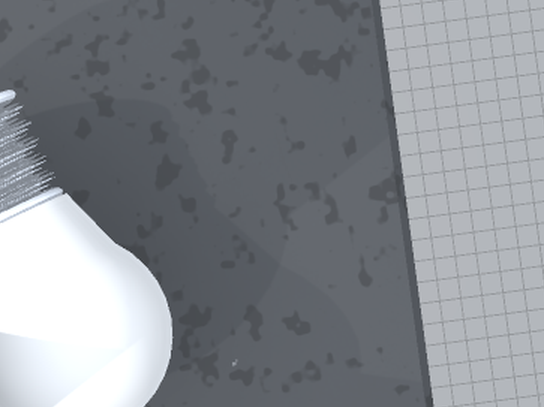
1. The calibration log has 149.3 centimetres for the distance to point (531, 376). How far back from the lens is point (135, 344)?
around 66.7 centimetres
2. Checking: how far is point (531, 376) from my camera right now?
149.3 centimetres
